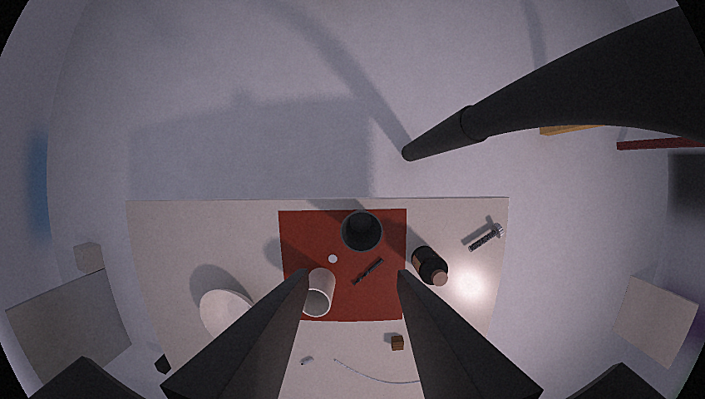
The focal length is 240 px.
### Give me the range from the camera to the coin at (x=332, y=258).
0.524 metres

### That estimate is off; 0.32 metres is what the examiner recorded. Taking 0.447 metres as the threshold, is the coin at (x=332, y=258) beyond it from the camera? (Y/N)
N

